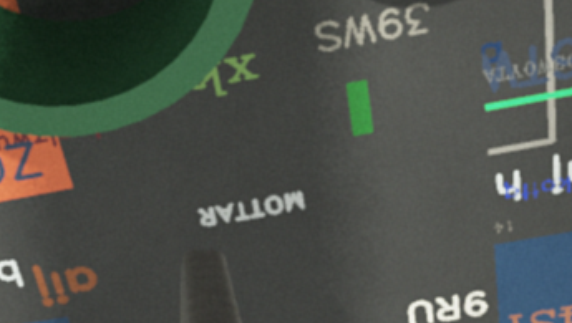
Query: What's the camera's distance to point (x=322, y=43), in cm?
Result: Roughly 28.3 cm from the viewpoint.
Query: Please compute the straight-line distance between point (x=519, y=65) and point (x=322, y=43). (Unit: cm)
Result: Looks like 5.7 cm.
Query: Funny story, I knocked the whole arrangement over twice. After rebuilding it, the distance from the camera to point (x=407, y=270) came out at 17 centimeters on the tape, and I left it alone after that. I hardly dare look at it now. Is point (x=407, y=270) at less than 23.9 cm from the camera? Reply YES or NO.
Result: YES
